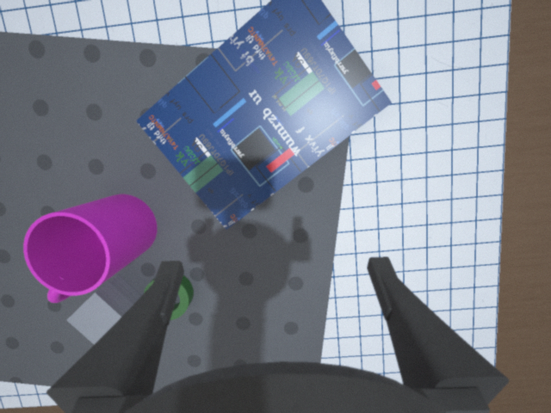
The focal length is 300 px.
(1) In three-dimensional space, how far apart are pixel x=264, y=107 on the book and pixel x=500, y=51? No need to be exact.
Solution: 0.24m
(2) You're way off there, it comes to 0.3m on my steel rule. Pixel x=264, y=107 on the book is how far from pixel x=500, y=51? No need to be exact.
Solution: 0.3m
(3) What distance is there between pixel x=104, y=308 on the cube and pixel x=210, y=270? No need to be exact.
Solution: 0.14m
